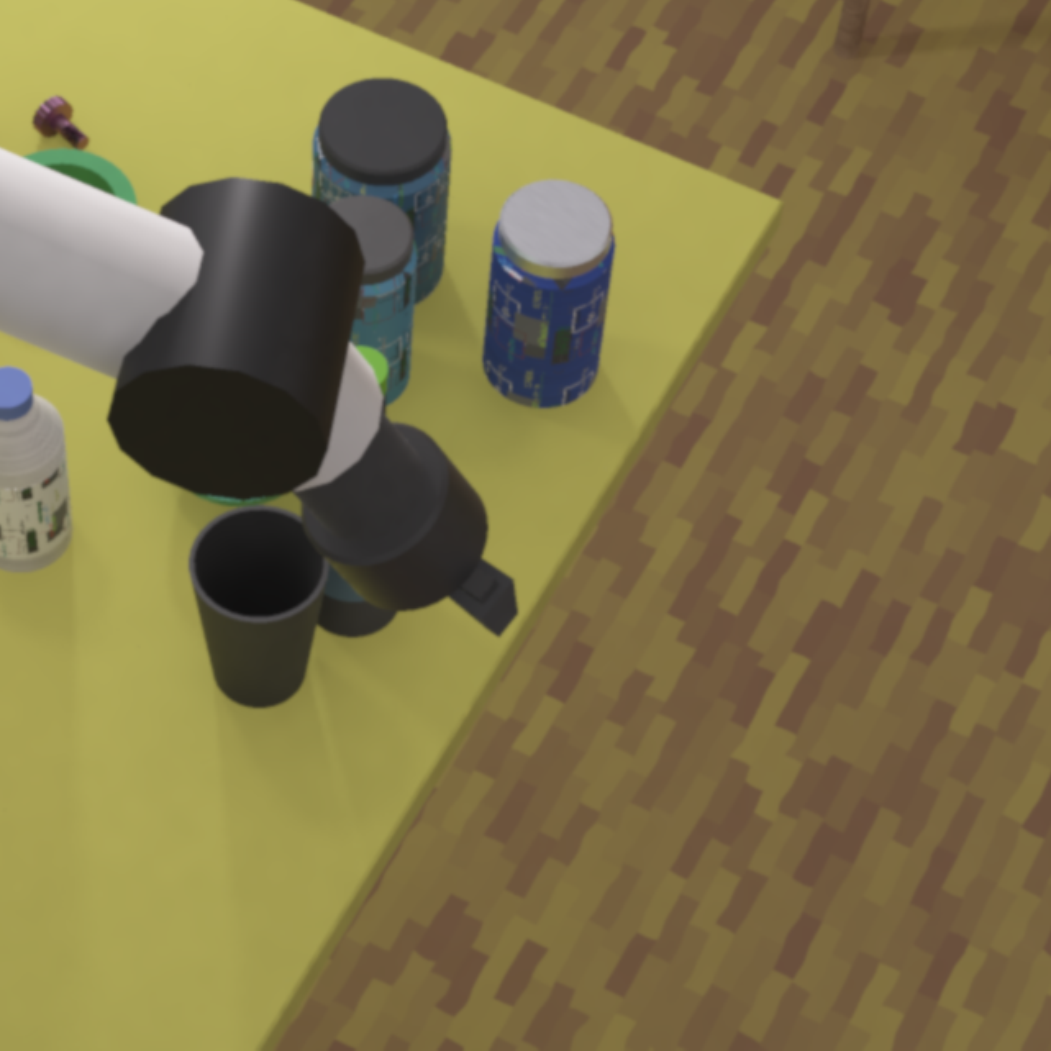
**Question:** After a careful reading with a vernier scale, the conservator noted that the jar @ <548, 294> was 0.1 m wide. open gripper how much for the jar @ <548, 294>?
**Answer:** 0.1 m.

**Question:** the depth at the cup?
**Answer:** 2.63 m.

